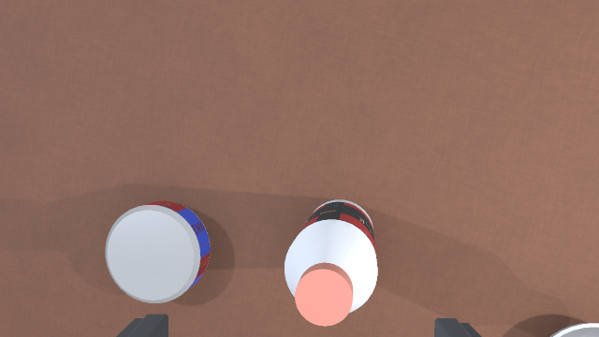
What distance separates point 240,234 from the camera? The depth of point 240,234 is 17 in.
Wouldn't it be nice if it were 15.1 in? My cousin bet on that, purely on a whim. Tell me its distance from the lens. The camera depth at point 240,234 is 17 in.
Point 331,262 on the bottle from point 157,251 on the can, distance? The straight-line distance between point 331,262 on the bottle and point 157,251 on the can is 7.7 in.
